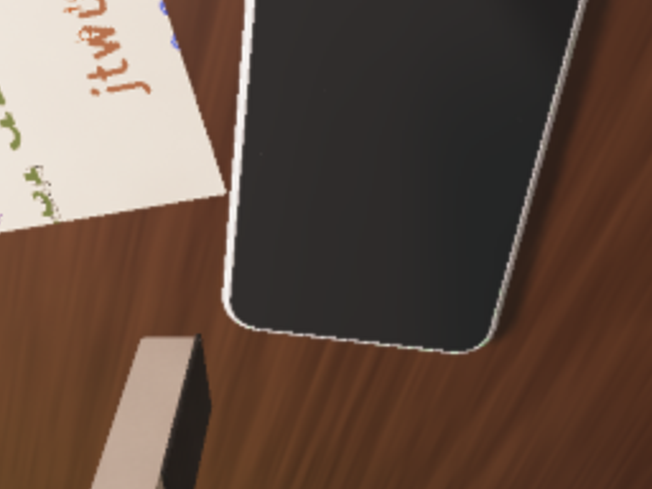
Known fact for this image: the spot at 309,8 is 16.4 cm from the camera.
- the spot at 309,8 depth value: 16.4 cm
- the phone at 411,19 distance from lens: 16.4 cm
